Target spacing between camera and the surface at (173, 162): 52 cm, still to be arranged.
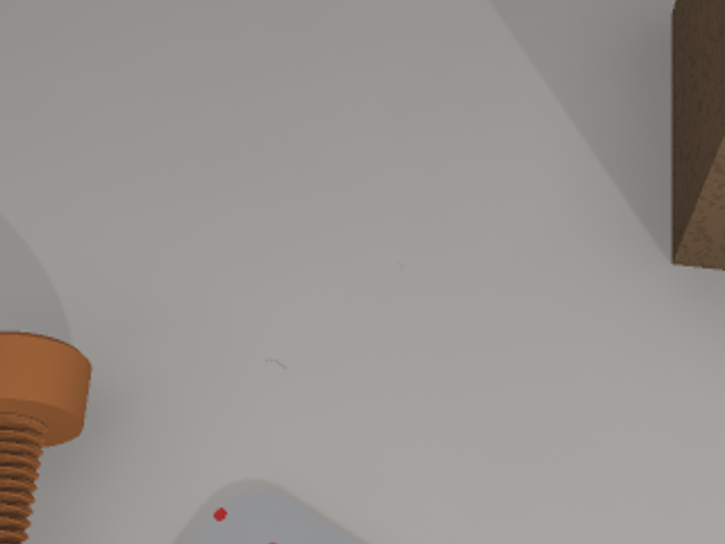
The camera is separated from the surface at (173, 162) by 26.3 cm.
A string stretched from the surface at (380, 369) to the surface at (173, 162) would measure 8.8 cm.
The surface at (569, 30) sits 27.8 cm from the camera.
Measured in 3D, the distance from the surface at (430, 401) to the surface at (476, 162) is 7.3 cm.
